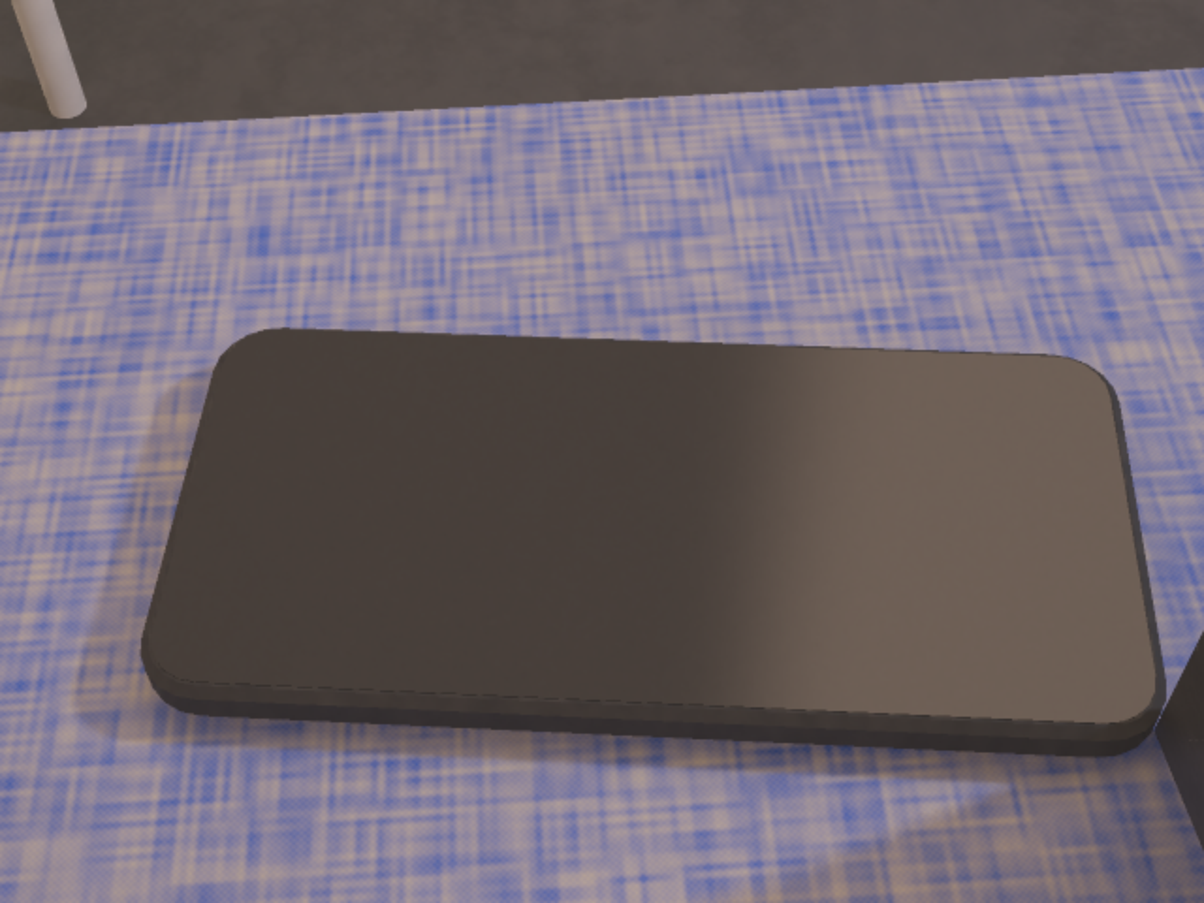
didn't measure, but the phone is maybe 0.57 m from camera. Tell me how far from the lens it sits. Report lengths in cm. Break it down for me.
Real size ≈ 15.2 cm
Edge pixels: (175, 514), (1145, 559)
Size in pixels = √((1145 - 175)² + (559 - 514)²) = 971 px
Focal length ≈ 1680 px
Distance from the camera = focal length × real size / size in pixels = 1680 × 15.2 / 971 = 26.3 cm
